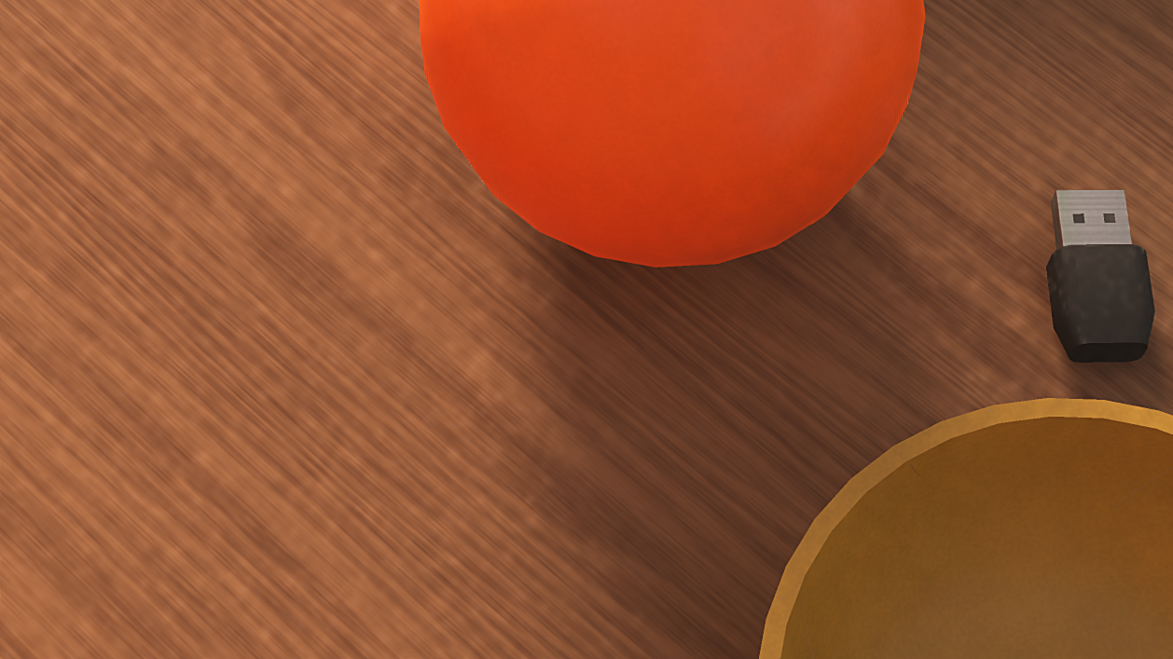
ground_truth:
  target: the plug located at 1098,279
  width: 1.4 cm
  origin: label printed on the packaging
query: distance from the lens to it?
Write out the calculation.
Actual size = 1.4 cm (as stated)
Endpoints: (1048, 281), (1148, 269)
Size in pixels = sqrt((1148 - 1048)**2 + (281 - 269)**2) = 101 px
Focal length ~ 2040 px
Depth = focal length * actual size / size in pixels = 2040 * 1.4 / 101 = 28.3 cm
